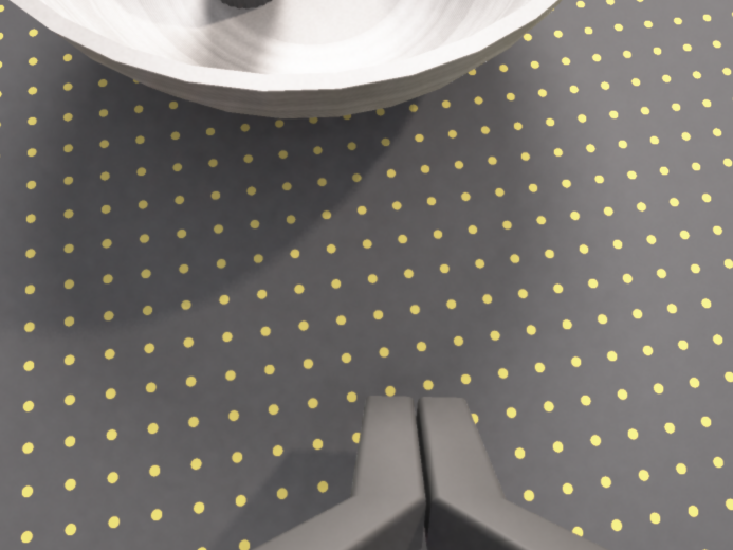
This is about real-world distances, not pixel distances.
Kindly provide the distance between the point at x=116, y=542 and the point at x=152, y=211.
About 2.9 in, straight-line.

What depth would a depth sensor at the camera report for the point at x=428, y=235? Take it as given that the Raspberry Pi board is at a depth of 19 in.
The camera is 4.5 in from the point at x=428, y=235.

